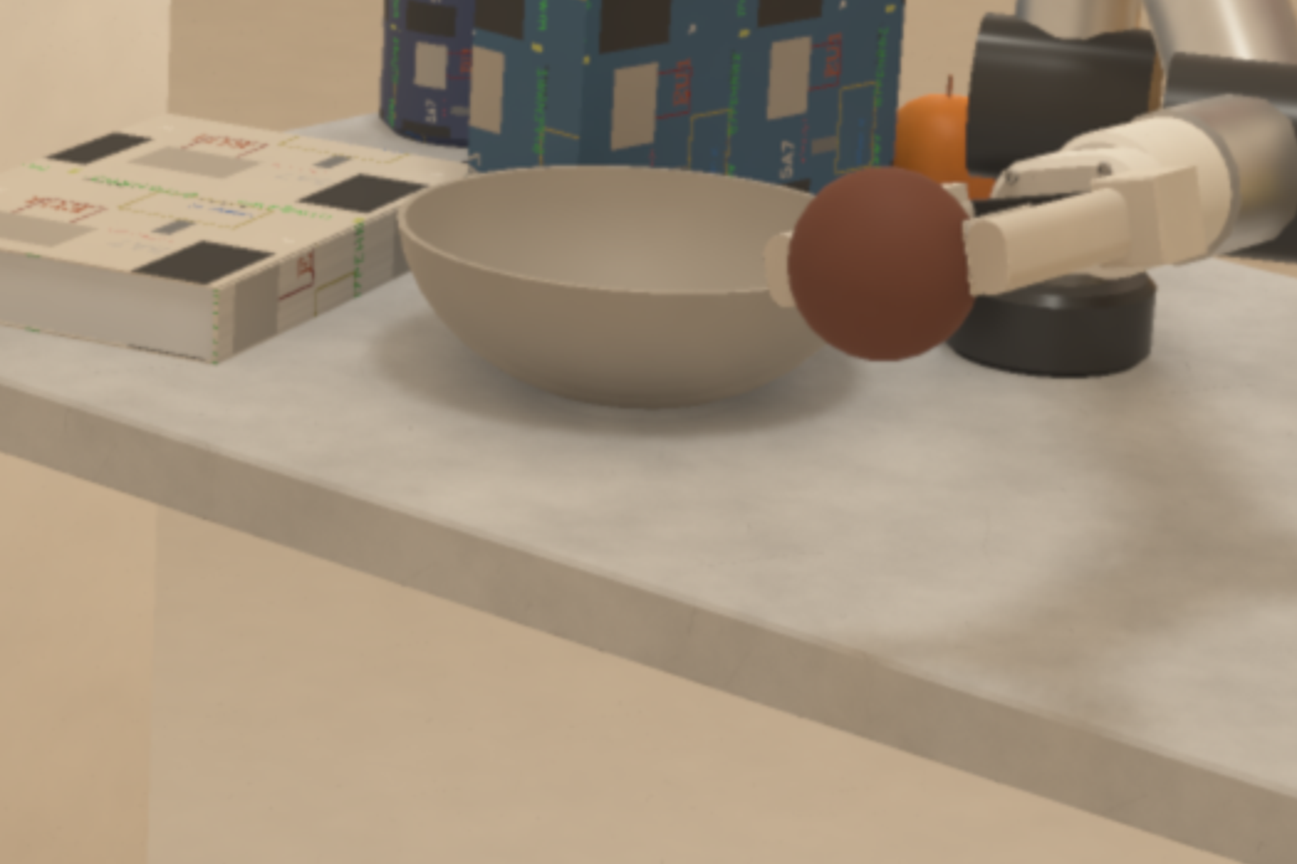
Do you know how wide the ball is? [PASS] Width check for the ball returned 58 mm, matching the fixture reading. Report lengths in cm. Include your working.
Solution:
Actual size ≈ 5.8 cm (as stated)
There's nothing to calculate: the width is 5.8 cm.
